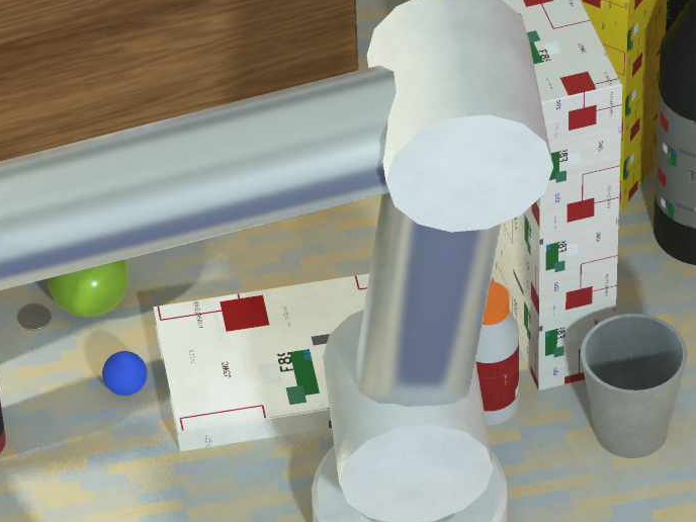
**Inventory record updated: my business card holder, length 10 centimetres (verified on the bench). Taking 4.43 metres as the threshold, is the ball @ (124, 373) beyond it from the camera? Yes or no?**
No.

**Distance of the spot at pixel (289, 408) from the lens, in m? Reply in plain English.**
It's 2.82 metres away.

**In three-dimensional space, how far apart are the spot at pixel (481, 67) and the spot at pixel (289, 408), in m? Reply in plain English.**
Looks like 0.46 metres.

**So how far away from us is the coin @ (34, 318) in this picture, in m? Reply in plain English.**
The camera is 2.91 metres from the coin @ (34, 318).

